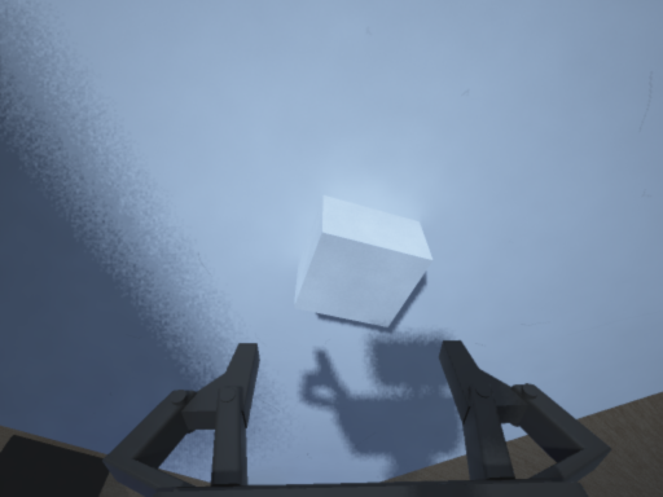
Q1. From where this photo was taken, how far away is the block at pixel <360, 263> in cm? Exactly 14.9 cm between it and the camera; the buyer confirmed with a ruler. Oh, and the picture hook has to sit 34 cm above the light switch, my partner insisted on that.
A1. It's 14.9cm.

